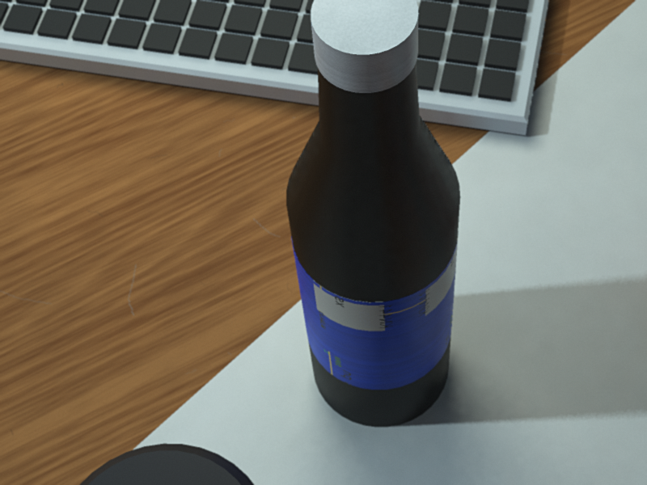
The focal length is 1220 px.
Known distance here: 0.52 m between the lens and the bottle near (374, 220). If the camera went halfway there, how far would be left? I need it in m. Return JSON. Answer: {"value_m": 0.26}
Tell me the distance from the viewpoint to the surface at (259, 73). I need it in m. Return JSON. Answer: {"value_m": 0.809}
